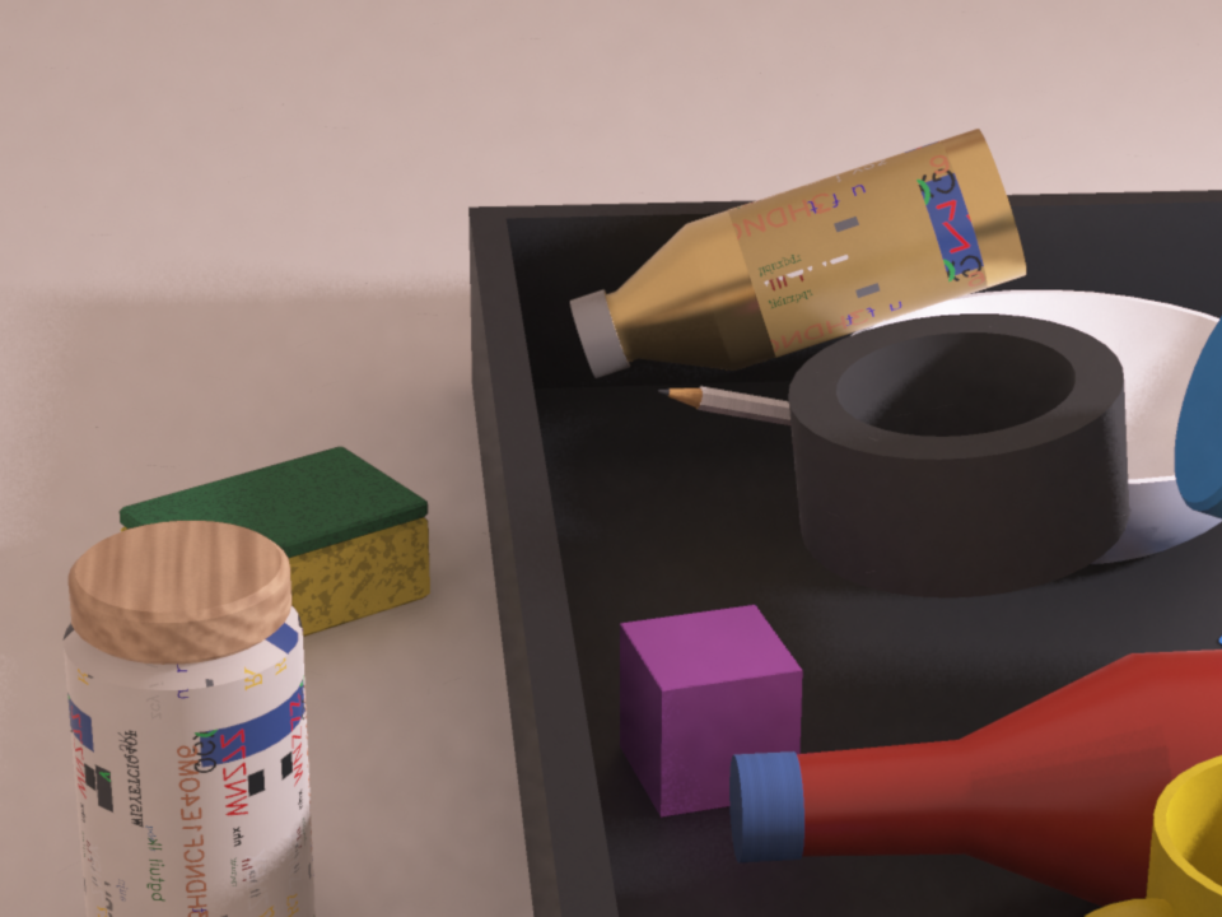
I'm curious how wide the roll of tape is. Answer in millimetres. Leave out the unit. 103
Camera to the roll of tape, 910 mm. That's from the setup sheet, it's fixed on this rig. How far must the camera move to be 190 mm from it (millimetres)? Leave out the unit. 720
